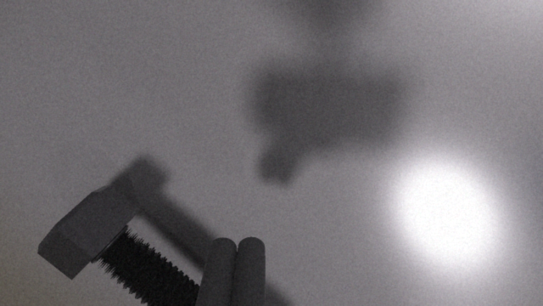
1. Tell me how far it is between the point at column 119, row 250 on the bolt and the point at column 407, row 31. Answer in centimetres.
12.9
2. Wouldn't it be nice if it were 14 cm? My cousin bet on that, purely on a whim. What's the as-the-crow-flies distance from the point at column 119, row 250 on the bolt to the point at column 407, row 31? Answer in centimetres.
12.9
